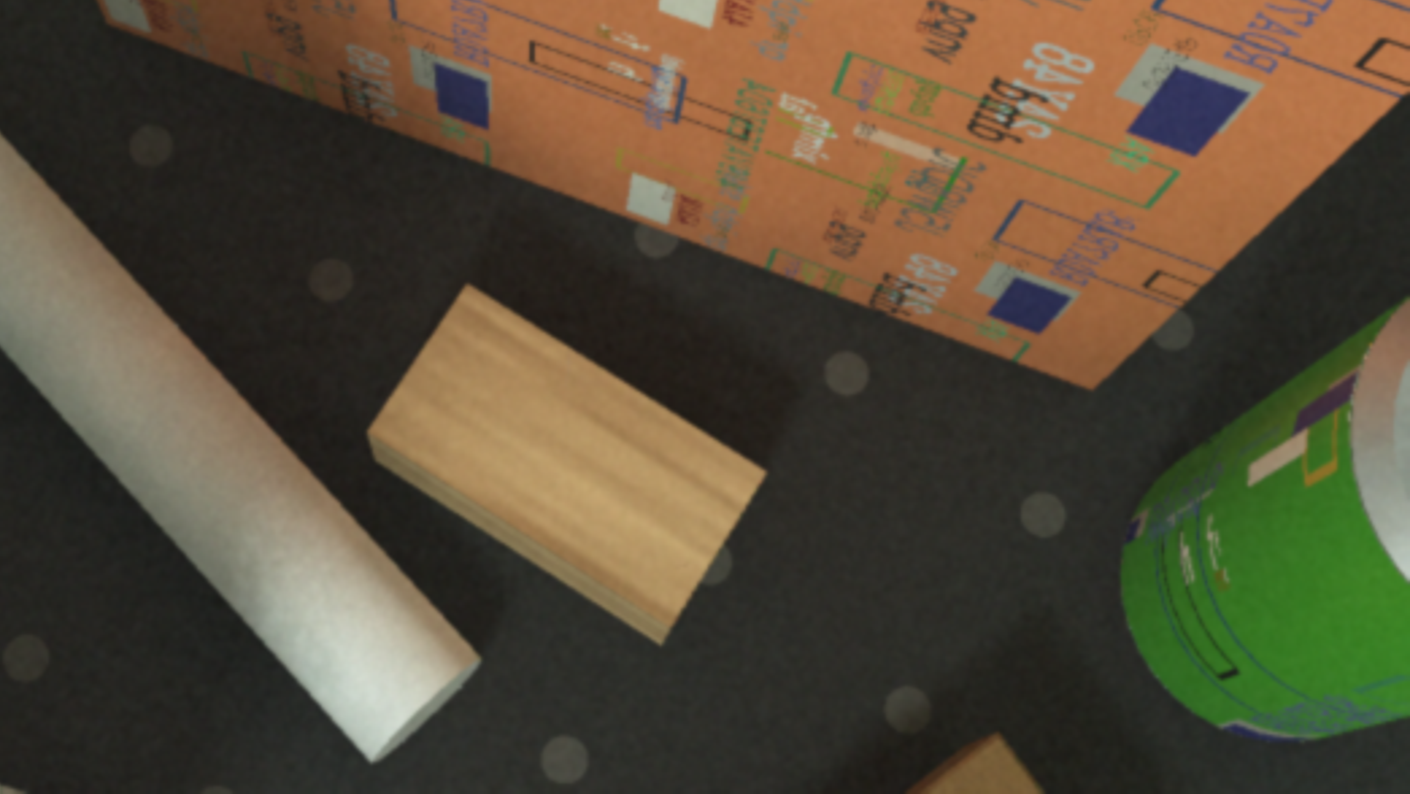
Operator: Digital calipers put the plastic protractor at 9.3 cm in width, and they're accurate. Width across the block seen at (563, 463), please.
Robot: It measures about 3.4 cm.
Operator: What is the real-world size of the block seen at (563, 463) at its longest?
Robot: Somewhere around 6 cm.
